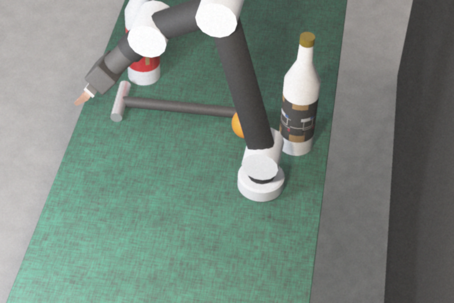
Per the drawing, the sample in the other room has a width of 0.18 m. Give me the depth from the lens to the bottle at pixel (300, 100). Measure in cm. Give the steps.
Physical span ≈ 7.4 cm
Edges: (283, 92), (318, 95)
Span in the image = √((318 - 283)² + (95 - 92)²) = 35 px
Focal length ≈ 980 px
Depth = focal length × physical span / span in the image = 980 × 7.4 / 35 = 207.2 cm
